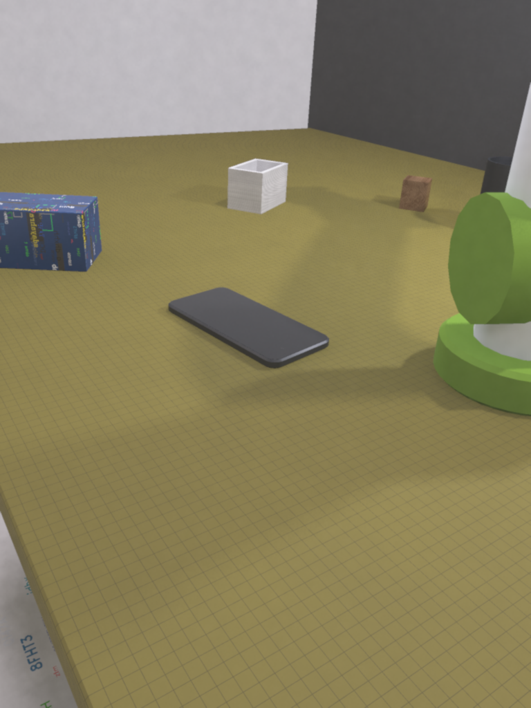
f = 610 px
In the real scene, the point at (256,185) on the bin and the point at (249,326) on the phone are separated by 41.3 centimetres, point to point.
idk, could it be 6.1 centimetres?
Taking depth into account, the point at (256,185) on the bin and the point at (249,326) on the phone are 41.3 centimetres apart.
